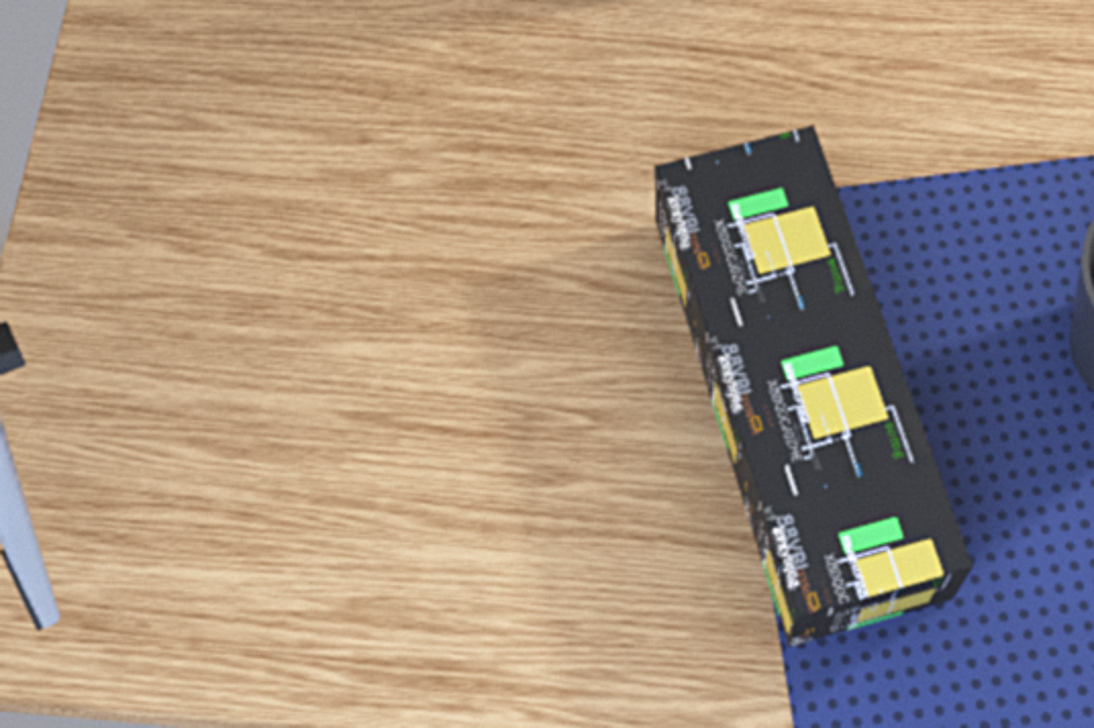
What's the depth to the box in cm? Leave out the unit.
78.5
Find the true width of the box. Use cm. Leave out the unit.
8.4
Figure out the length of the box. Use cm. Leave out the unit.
22
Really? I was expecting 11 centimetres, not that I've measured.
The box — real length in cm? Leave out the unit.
22
